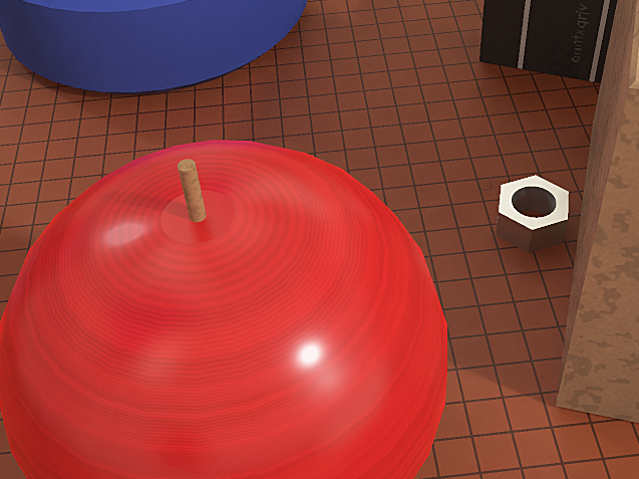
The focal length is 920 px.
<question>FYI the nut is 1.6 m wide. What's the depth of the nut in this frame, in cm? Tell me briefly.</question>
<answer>About 22.6 centimeters.</answer>
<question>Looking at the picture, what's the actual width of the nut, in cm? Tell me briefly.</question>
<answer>I think there's been a mix-up: it looks like 1.6 centimeters, not 1.6 m.</answer>
